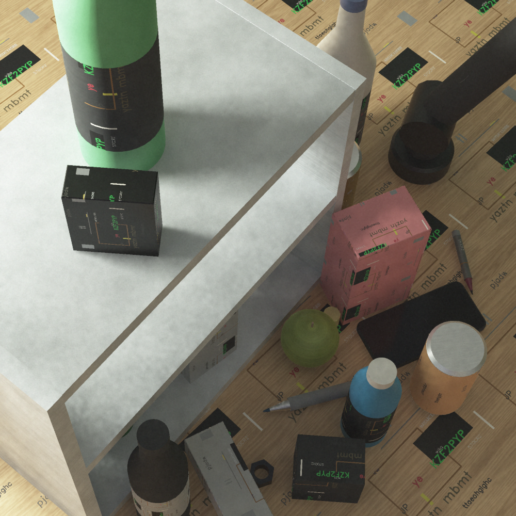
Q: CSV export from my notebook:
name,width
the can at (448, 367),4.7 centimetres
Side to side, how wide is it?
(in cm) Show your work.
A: Real size ~ 4.7 cm (as stated)
So the width is 4.7 cm.
